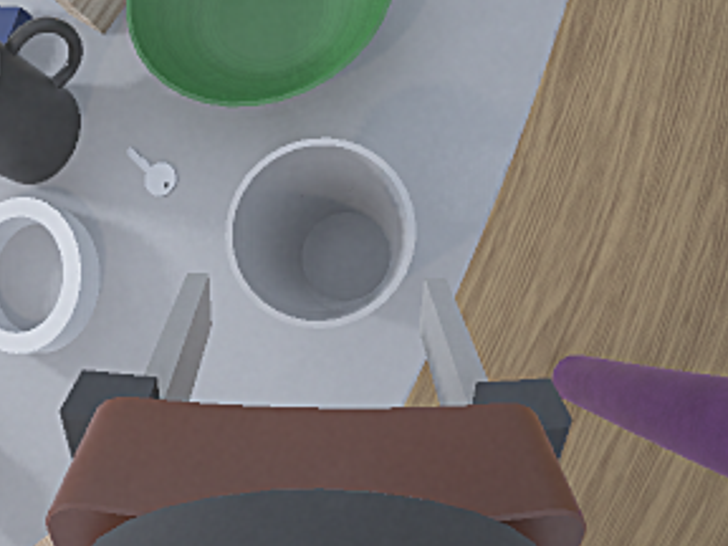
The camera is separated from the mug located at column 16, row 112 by 30.3 cm.
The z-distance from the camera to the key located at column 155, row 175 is 36.2 cm.
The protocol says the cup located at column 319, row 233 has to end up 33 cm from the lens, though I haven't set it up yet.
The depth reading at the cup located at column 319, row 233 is 34.8 cm.
